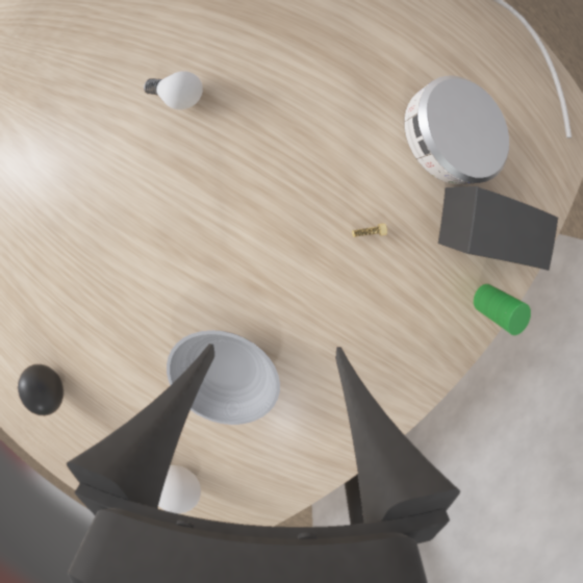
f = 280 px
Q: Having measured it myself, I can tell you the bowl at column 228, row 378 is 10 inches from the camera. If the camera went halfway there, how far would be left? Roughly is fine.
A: 5 inches
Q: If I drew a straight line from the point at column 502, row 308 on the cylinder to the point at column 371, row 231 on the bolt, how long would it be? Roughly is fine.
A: 5 inches
